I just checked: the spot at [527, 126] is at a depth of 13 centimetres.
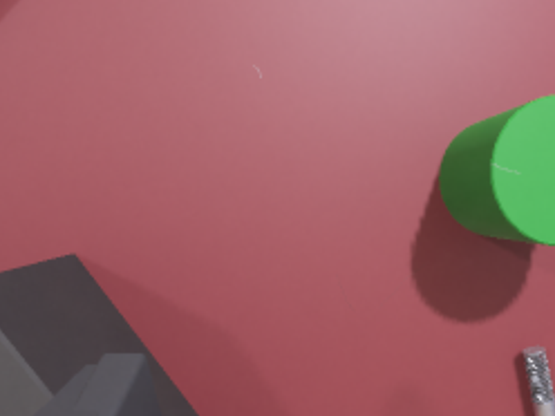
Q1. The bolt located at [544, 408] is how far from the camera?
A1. 16.6 centimetres

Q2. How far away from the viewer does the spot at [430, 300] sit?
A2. 17.4 centimetres

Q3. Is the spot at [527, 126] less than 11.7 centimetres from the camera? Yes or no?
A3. no

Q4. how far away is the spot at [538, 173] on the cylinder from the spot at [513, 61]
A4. 5.8 centimetres

